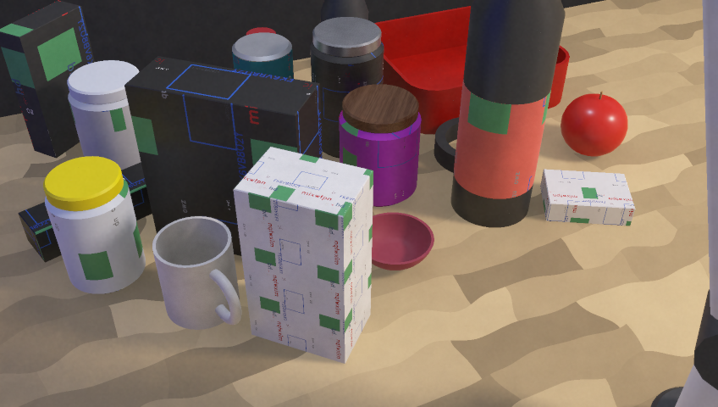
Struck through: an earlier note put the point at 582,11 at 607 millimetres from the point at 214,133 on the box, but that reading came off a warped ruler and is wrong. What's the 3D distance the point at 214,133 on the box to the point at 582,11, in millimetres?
Approximately 816 millimetres.

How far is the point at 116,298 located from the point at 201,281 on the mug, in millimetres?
Approximately 121 millimetres.

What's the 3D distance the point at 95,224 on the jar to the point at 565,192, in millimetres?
Approximately 490 millimetres.

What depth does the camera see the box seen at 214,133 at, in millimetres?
Approximately 677 millimetres.

